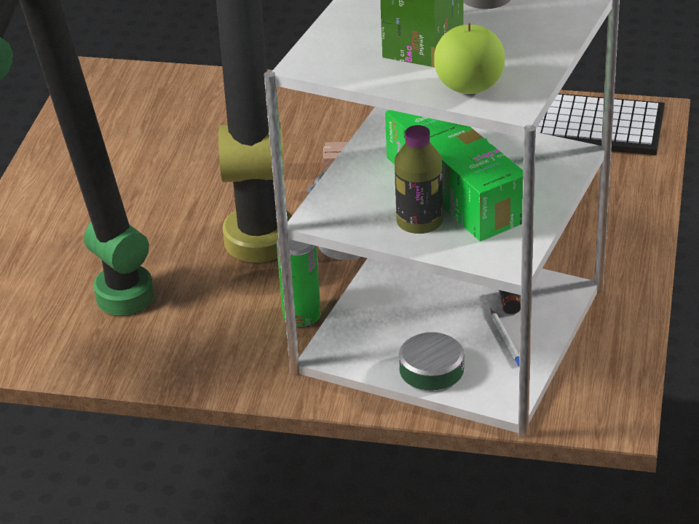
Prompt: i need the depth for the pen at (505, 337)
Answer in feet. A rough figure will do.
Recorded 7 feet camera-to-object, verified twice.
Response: 7

